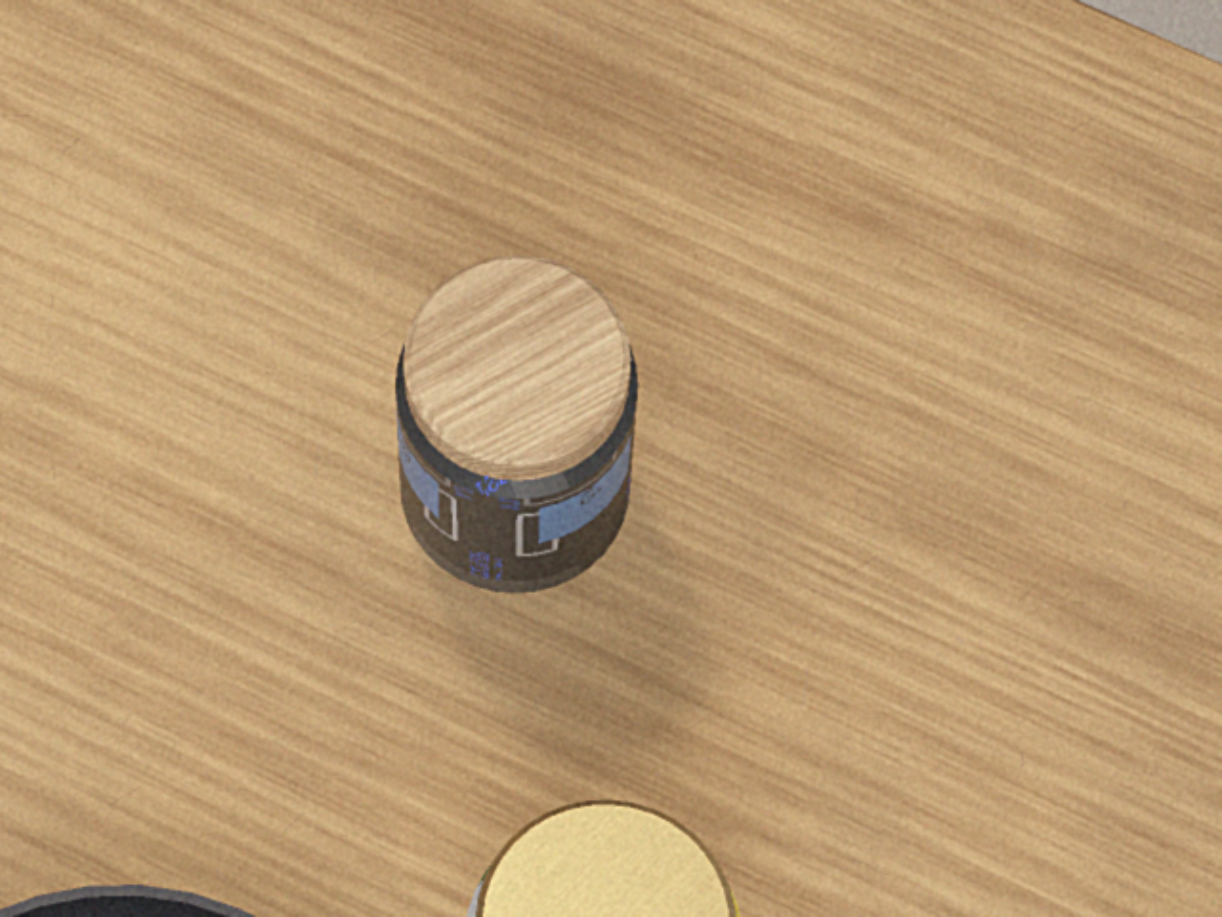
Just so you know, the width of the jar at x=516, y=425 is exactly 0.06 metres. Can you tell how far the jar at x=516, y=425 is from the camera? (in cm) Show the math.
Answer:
Actual size = 6.0 cm (given)
Endpoints: (398, 424), (634, 424)
Apparent size = 634 - 398 = 236 px
Focal length ~ 4690 px
Distance = focal length * actual size / apparent size = 4690 * 6.0 / 236 = 119.2 cm
